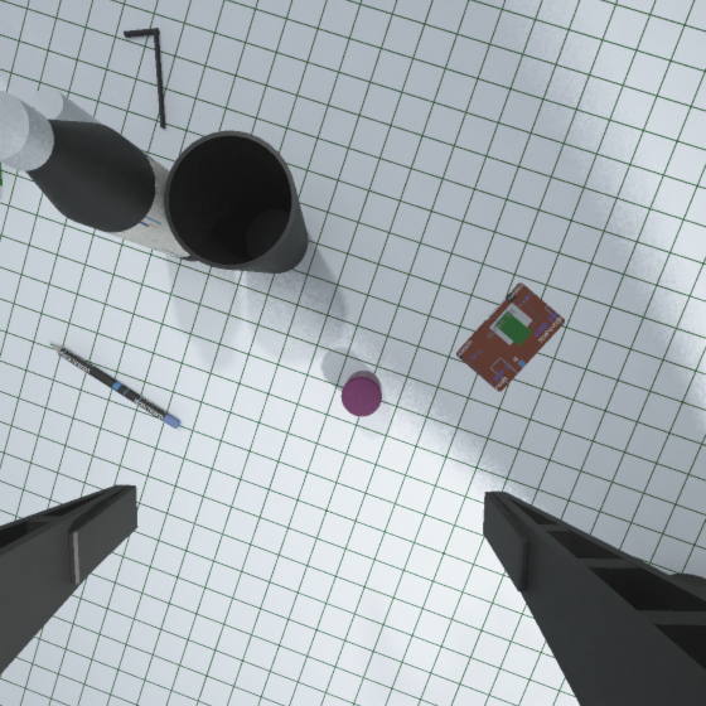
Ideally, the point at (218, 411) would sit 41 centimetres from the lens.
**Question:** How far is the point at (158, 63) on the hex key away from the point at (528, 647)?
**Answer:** Taking depth into account, the point at (158, 63) on the hex key and the point at (528, 647) are 63.8 centimetres apart.

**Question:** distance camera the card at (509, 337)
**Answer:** The camera is separated from the card at (509, 337) by 33.9 centimetres.

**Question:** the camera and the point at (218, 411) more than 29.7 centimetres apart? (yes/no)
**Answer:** Yes.

